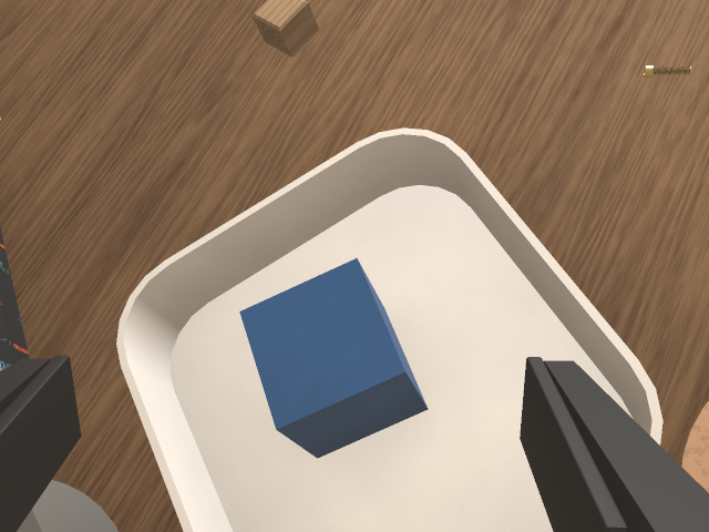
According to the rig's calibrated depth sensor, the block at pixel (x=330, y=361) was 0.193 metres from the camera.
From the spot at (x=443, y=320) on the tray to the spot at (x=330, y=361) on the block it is 0.051 metres.
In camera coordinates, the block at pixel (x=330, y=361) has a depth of 0.193 metres.
